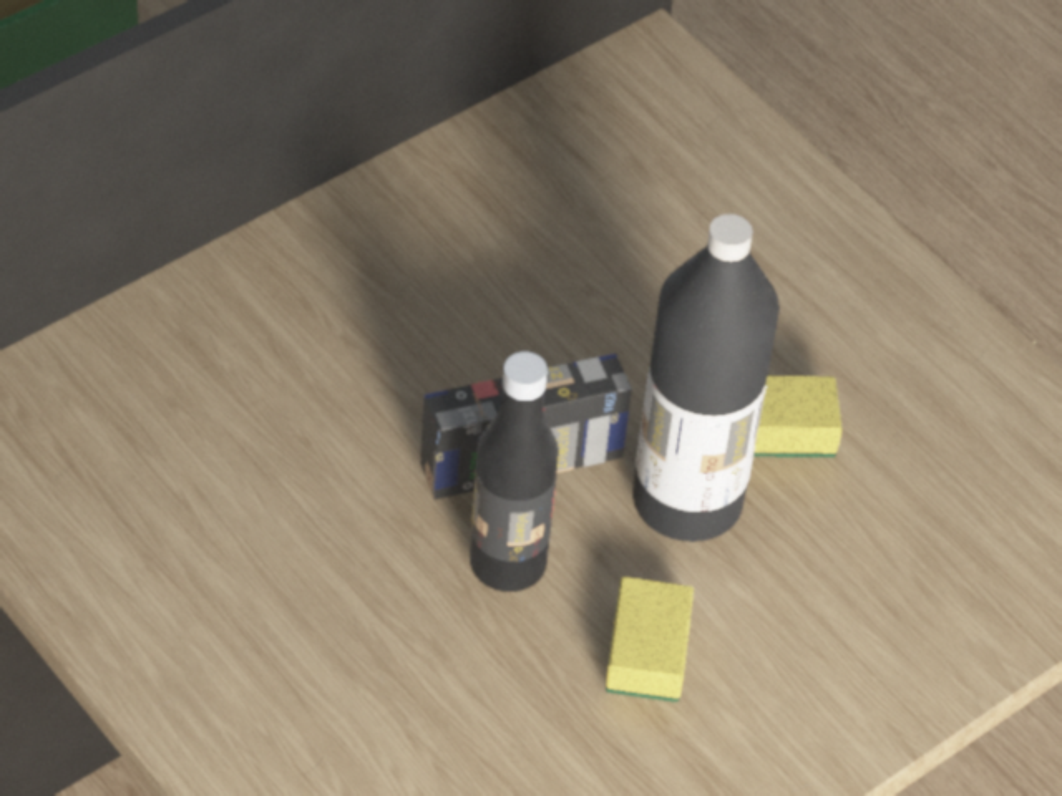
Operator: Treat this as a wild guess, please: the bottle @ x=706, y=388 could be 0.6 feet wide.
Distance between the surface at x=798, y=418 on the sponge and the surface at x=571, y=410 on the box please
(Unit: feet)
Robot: Roughly 0.6 feet
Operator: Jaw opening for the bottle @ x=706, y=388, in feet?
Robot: Roughly 0.3 feet
